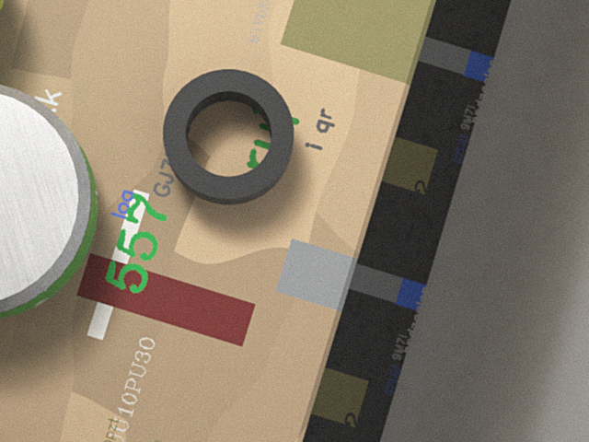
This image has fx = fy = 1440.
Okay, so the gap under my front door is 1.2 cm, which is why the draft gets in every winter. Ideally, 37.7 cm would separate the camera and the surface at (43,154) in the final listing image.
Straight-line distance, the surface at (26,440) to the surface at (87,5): 16.8 cm.
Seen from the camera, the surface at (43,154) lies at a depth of 51.6 cm.
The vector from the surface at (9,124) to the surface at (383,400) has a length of 96.4 cm.
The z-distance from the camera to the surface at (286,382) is 54.6 cm.
